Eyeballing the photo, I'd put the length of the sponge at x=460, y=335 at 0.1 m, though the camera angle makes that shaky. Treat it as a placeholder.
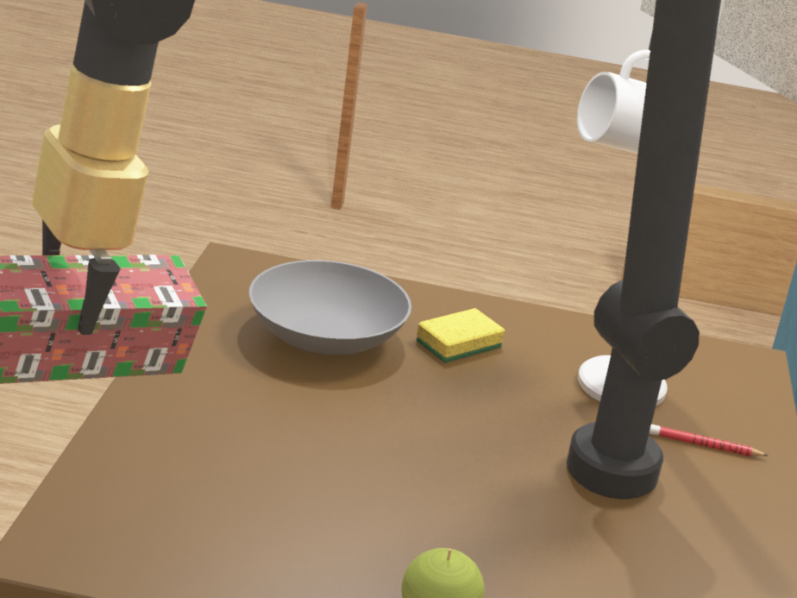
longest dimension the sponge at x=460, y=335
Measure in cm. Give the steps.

Distance from the camera ≈ 158.4 cm
Opposite edges: (423, 345), (498, 326)
Apparent size = √((498 − 423)² + (345 − 326)²) = 77 px
Focal length ≈ 1380 px
Actual size = distance from the camera × apparent size ÷ focal length = 158.4 × 77 ÷ 1380 = 8.8 cm
